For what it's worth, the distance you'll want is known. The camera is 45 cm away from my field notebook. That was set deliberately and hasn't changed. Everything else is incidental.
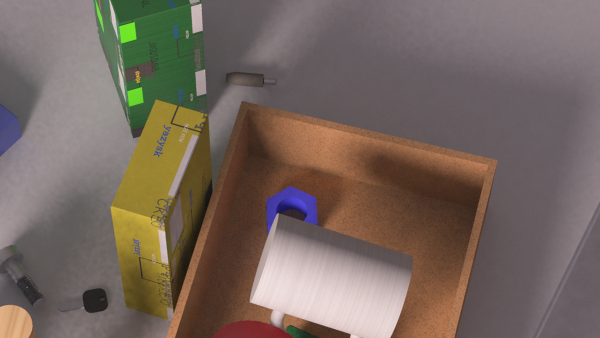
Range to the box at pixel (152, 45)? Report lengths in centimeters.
approx. 149 cm
